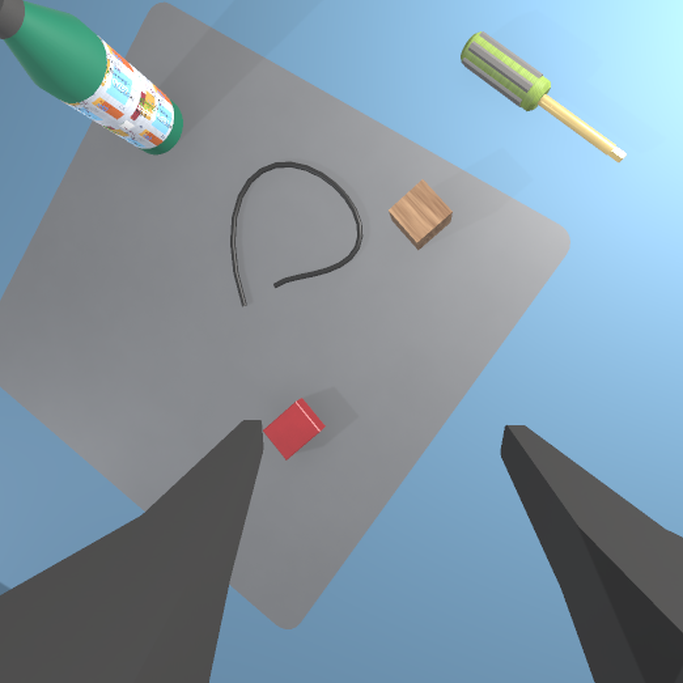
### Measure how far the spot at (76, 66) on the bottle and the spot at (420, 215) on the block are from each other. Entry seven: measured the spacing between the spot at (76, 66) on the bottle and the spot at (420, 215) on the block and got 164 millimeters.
164 millimeters

